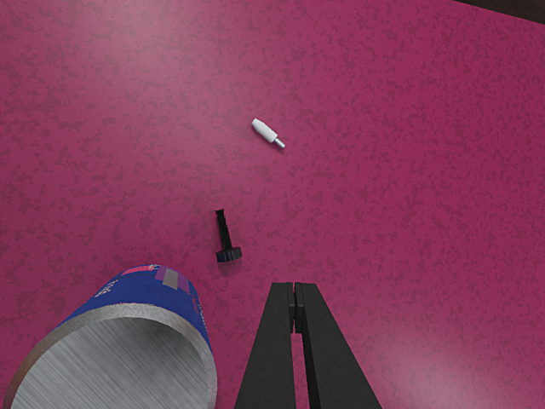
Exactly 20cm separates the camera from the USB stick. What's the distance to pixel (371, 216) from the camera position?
27.4cm from the camera.
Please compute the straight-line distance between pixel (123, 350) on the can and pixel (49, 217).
It's about 13.7cm.
